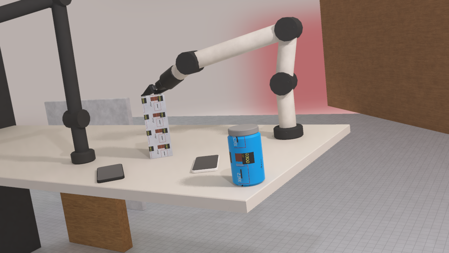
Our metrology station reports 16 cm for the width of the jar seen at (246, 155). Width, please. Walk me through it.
Actual span ~ 16.0 cm (as stated)
No estimate is needed, so the answer is 16.0 cm.
